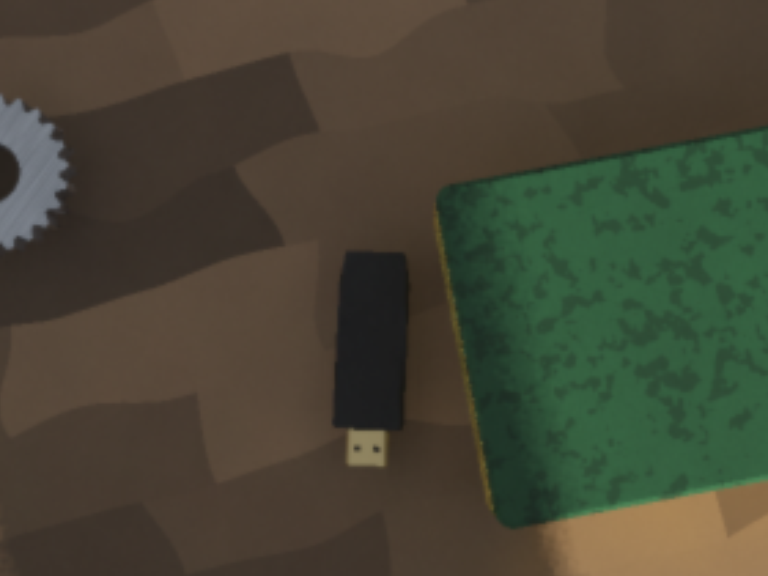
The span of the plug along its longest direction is 0.04m.
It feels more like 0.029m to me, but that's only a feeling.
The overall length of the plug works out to 0.04m.
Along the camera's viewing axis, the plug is 0.332m out.
